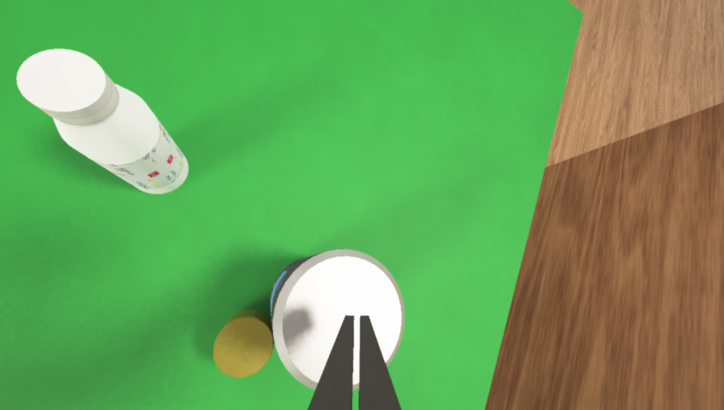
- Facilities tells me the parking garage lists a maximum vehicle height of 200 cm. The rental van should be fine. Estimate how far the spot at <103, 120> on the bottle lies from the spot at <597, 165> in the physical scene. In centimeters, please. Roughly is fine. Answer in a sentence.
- The direct distance between the spot at <103, 120> on the bottle and the spot at <597, 165> works out to 87 cm.
